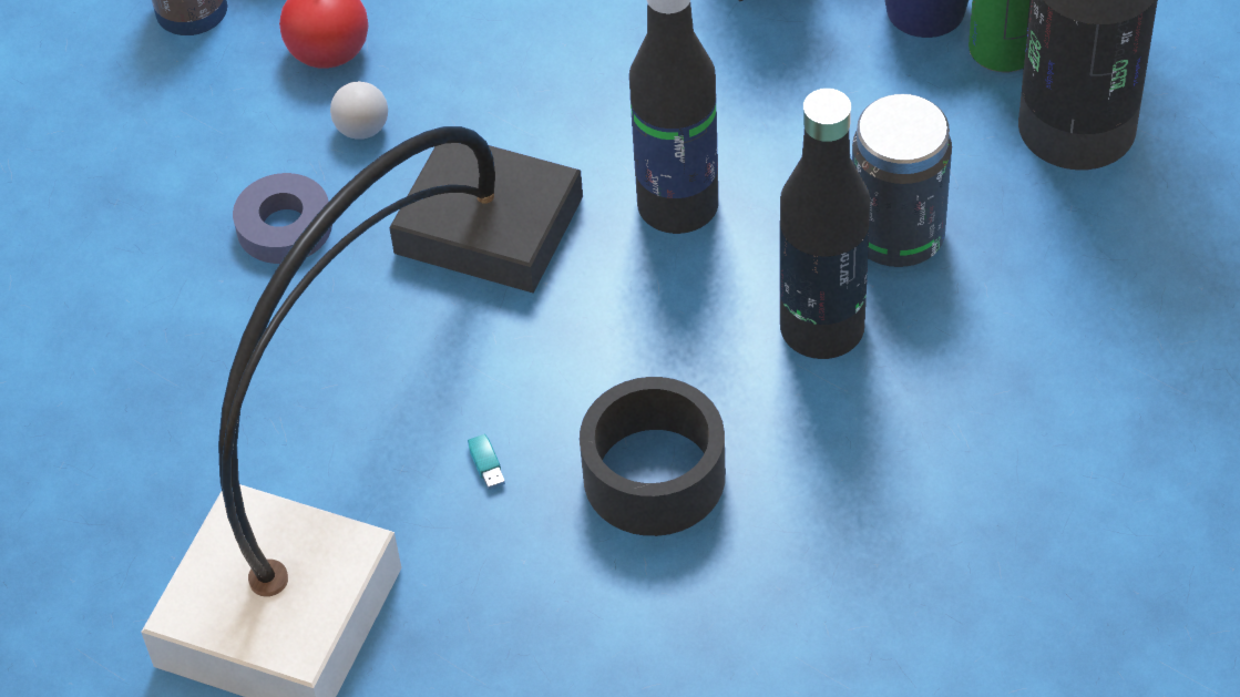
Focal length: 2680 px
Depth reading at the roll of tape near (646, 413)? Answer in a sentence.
Measured from the camera, the roll of tape near (646, 413) is 6 feet away.

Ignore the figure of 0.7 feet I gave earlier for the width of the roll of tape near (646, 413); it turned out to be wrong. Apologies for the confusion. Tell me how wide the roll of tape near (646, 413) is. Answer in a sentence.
Edge to edge, the roll of tape near (646, 413) spans 0.3 feet.

